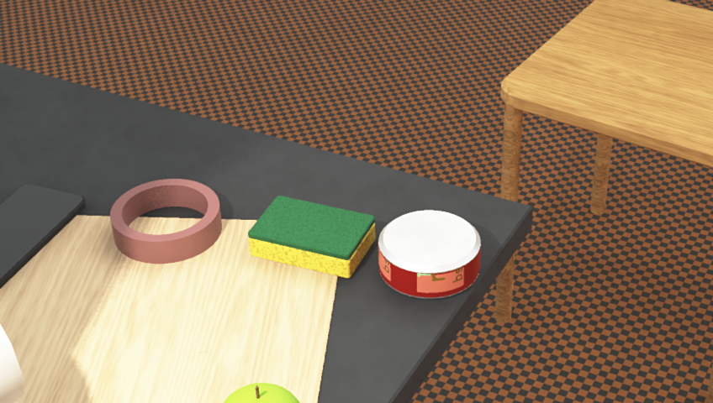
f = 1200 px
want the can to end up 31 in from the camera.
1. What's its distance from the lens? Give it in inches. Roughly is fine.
38 in
